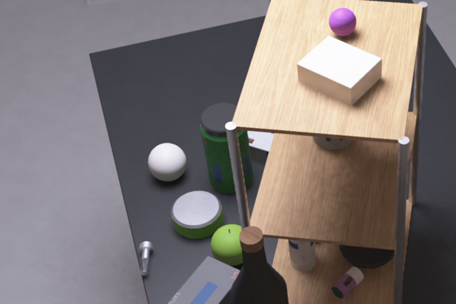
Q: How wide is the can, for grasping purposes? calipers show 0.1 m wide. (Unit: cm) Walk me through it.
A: Actual span ≈ 10.0 cm (as stated)
Answer: 10.0 cm
